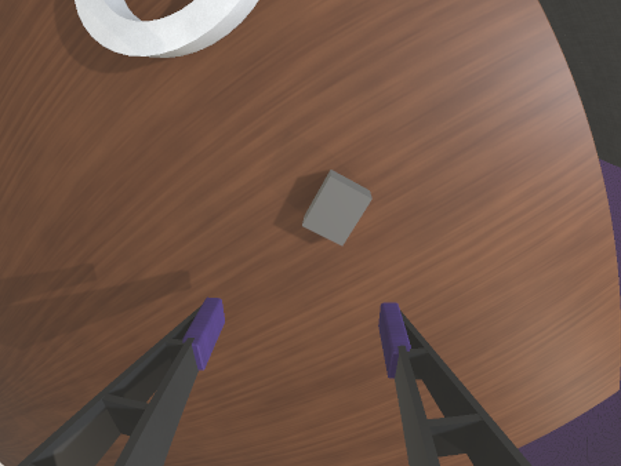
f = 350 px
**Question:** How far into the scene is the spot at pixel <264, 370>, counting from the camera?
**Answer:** 25.6 centimeters

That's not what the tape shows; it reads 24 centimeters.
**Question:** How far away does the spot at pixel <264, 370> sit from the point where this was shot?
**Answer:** 24 centimeters

